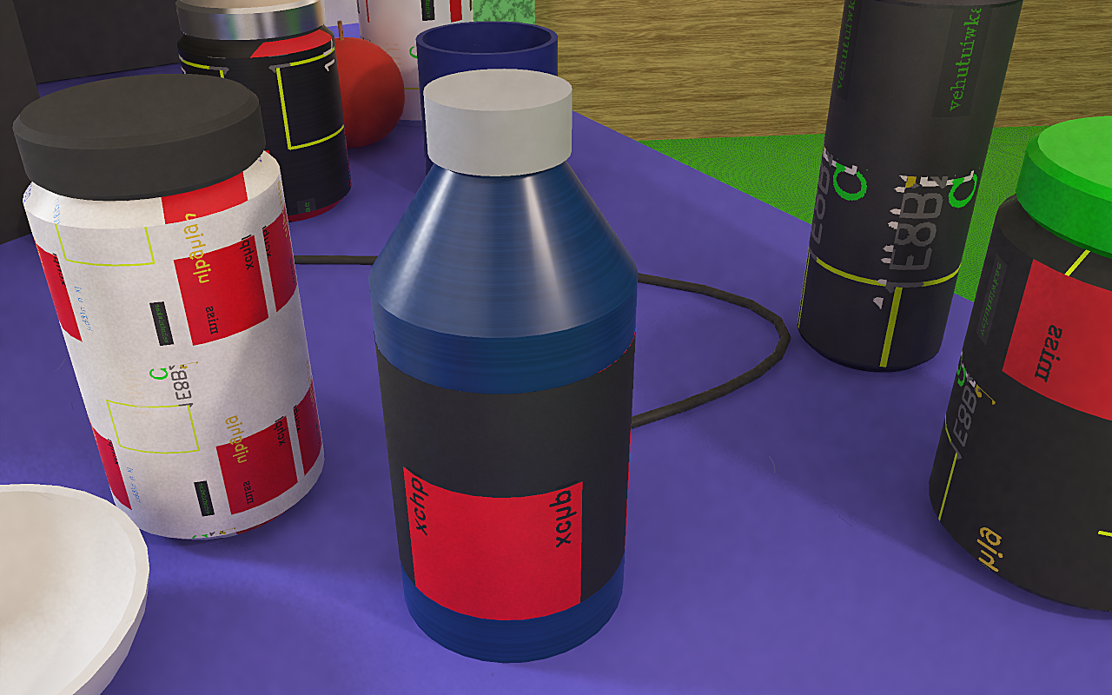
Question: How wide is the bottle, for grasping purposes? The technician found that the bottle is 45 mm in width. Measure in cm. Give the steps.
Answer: Actual size = 4.5 cm (given)
So the width is 4.5 cm.
